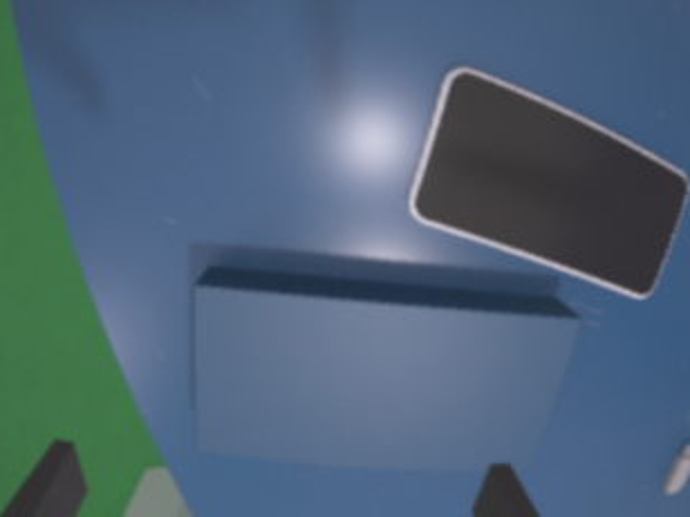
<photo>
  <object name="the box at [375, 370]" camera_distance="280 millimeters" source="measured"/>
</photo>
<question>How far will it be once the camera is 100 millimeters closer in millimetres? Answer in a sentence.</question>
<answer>It works out to 180 millimeters.</answer>
